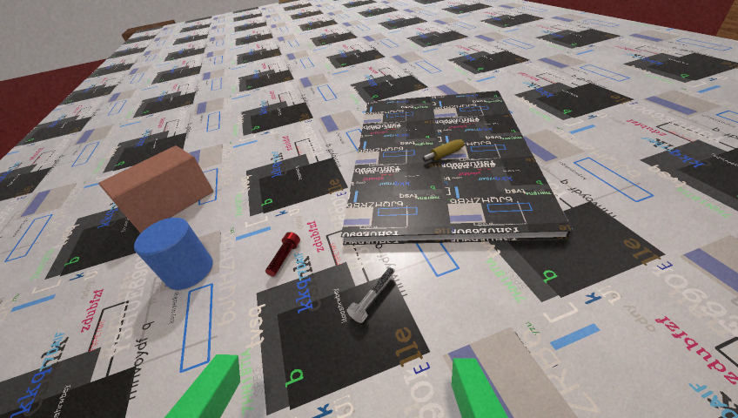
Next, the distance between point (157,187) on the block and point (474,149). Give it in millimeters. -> It comes to 282 millimetres.
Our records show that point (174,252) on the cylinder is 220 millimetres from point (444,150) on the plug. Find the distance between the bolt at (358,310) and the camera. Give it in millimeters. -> 184 millimetres.
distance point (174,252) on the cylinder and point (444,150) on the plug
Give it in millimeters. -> The answer is 220 millimetres.
